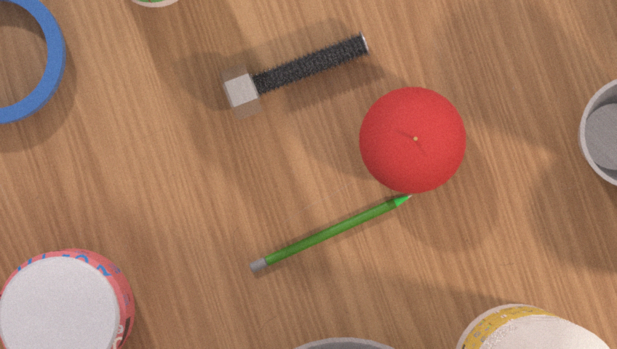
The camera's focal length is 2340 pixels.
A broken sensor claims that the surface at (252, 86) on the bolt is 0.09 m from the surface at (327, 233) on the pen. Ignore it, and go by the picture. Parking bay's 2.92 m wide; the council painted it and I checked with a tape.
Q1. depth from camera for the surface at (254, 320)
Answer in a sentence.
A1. The camera sees the surface at (254, 320) at a depth of 1.62 m.

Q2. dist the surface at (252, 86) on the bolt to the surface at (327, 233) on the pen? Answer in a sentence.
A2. From the surface at (252, 86) on the bolt to the surface at (327, 233) on the pen it is 0.12 m.

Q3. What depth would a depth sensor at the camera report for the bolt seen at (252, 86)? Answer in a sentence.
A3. The camera depth at the bolt seen at (252, 86) is 1.59 m.

